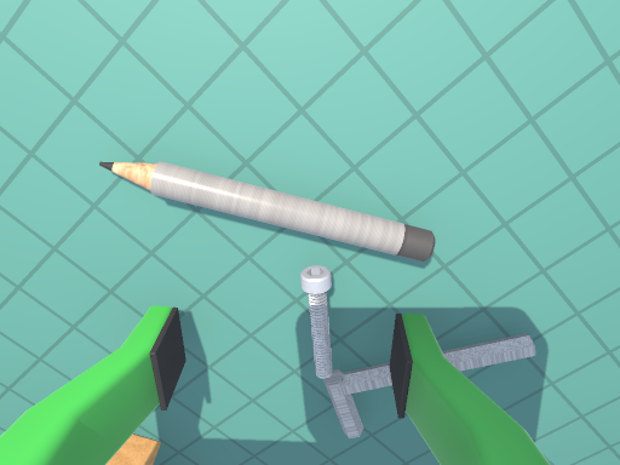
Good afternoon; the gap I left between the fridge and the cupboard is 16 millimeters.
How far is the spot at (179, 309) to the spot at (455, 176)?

approximately 97 millimeters

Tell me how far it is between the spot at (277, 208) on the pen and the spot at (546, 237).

approximately 81 millimeters

